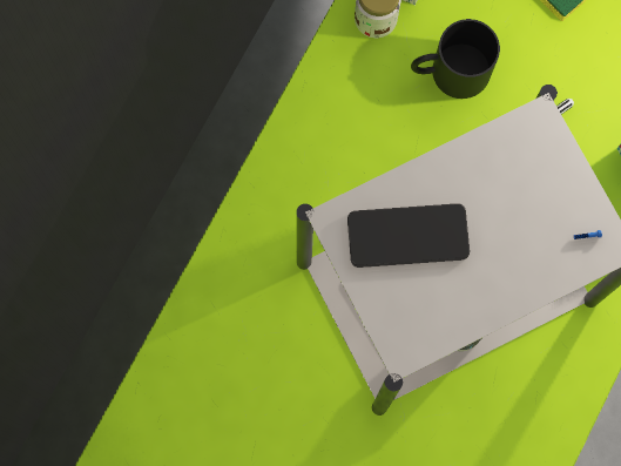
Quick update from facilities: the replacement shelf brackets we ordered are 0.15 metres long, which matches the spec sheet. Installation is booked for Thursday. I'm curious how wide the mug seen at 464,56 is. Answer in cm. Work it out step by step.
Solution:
Distance from the camera ≈ 198.6 cm
Edge pixels: (438, 85), (492, 30)
Size in the image = √((492 − 438)² + (85 − 30)²) = 77 px
Focal length ≈ 1380 px
Physical size = distance from the camera × size in the image ÷ focal length = 198.6 × 77 ÷ 1380 = 11.1 cm
